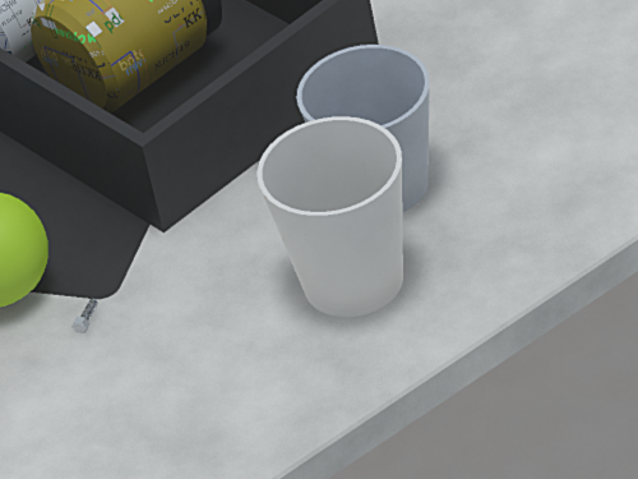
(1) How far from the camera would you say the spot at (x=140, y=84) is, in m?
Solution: Close to 2.6 metres.
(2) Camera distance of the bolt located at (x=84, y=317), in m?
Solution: About 2.48 metres.
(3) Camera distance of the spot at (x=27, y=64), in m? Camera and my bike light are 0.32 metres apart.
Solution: It's roughly 2.56 metres from the lens.
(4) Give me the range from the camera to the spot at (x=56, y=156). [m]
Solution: It's 2.59 metres away.
